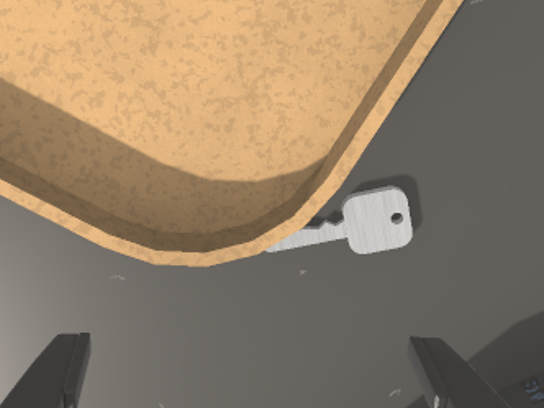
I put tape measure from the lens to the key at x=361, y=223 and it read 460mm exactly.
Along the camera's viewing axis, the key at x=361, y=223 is 460mm out.
